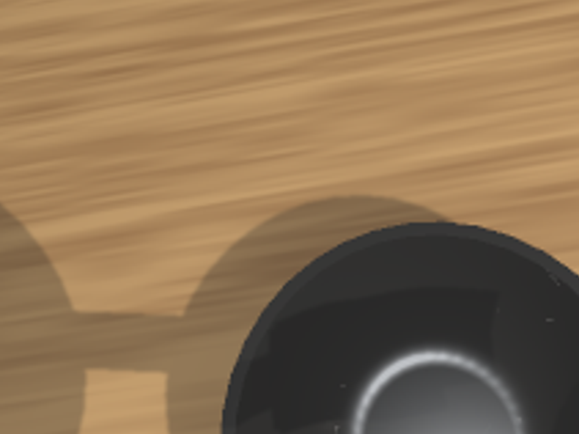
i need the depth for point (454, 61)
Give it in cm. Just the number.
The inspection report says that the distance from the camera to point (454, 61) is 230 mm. 23
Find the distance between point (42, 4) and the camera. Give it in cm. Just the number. 26.4
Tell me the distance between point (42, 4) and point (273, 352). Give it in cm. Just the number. 14
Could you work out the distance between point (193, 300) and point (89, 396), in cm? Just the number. 3.3
